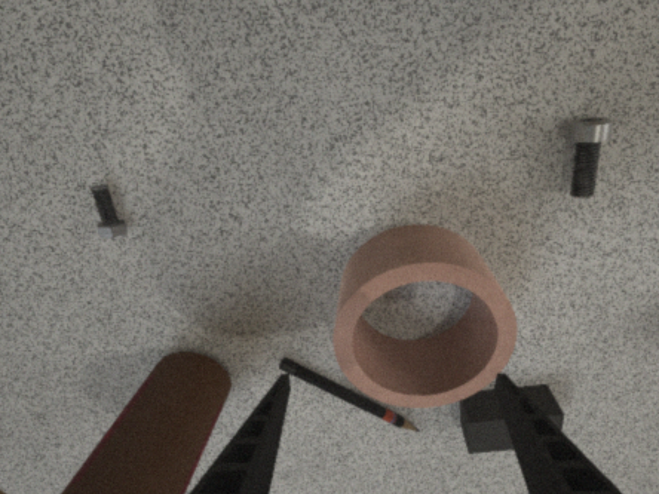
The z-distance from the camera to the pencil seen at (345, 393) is 10 inches.
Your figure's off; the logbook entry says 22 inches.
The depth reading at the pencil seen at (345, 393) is 22 inches.
